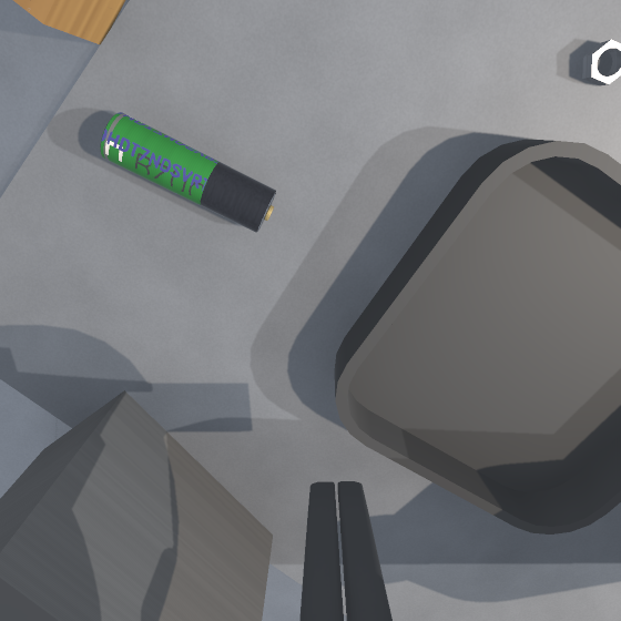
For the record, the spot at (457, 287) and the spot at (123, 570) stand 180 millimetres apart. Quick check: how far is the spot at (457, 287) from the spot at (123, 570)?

180 millimetres.

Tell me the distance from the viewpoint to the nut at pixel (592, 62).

168 millimetres.

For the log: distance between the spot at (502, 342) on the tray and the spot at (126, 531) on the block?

185 millimetres.

